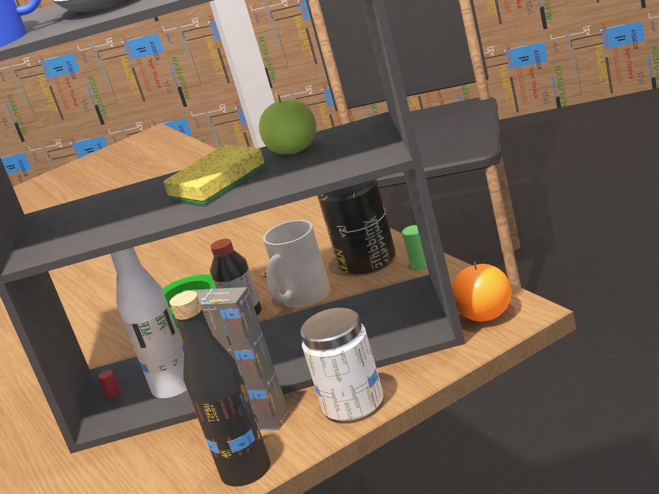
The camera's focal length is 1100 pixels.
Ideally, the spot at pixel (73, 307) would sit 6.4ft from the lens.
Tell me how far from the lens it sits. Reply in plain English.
Maybe 5.8ft.

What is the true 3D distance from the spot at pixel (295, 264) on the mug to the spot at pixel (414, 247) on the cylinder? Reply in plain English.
Roughly 0.6ft.

